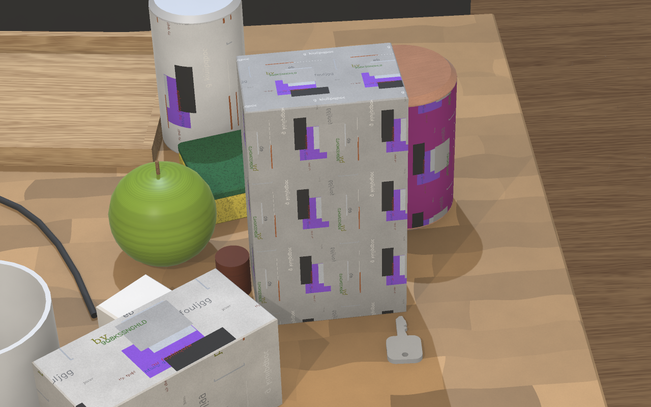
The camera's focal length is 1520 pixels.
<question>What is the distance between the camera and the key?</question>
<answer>95.4 cm.</answer>
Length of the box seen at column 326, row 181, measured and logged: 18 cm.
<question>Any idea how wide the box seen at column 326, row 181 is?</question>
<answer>10.1 cm.</answer>
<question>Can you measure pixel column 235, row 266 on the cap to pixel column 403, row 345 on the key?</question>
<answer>12.4 cm.</answer>
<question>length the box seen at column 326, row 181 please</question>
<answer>18 cm.</answer>
